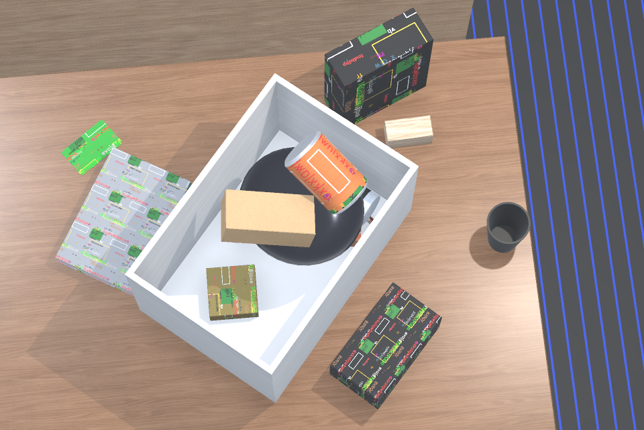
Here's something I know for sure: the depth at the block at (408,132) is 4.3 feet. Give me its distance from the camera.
4.3 feet

